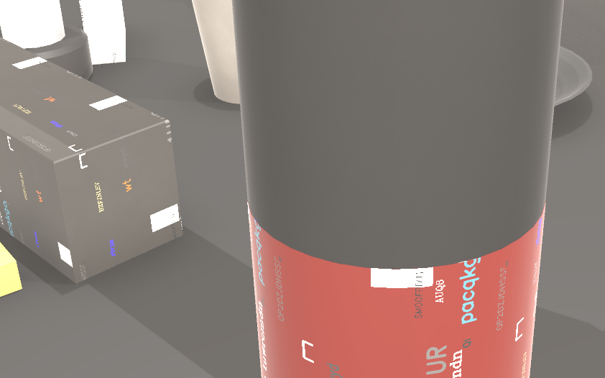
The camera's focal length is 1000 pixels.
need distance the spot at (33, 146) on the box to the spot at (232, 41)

229 millimeters

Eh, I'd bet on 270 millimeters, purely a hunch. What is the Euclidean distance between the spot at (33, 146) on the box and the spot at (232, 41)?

229 millimeters

